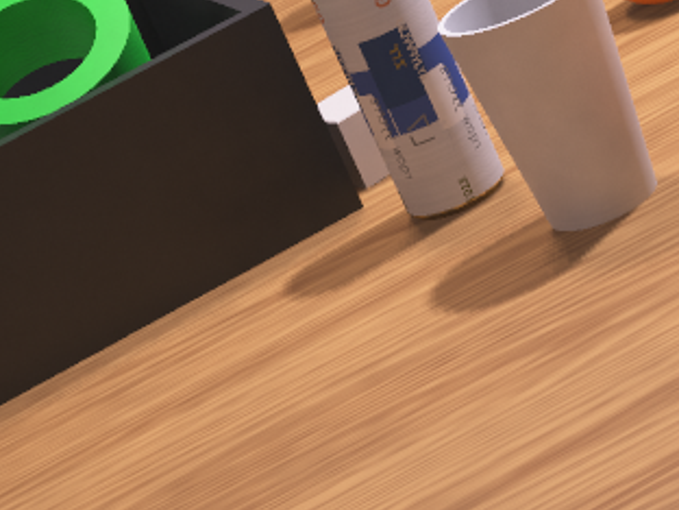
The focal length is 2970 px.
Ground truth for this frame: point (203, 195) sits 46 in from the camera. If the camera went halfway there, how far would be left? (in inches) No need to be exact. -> 23 in.
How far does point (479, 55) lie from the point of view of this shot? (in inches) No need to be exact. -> 41 in.
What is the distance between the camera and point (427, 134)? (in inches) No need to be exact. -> 44 in.
